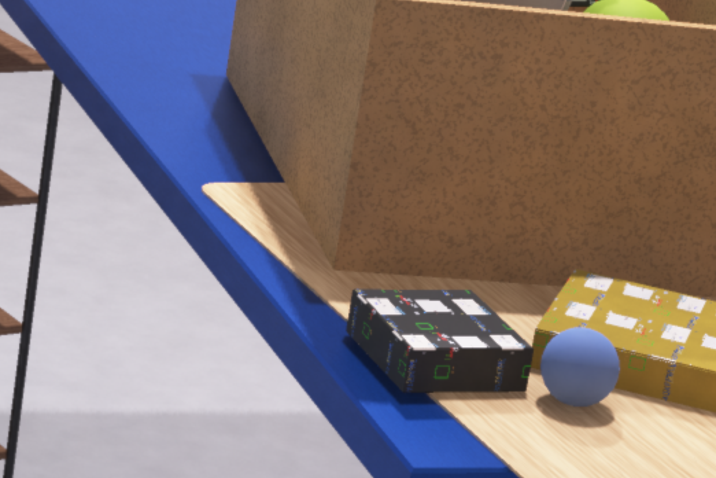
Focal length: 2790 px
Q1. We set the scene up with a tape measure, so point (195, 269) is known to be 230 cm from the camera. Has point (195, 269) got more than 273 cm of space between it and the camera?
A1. No.

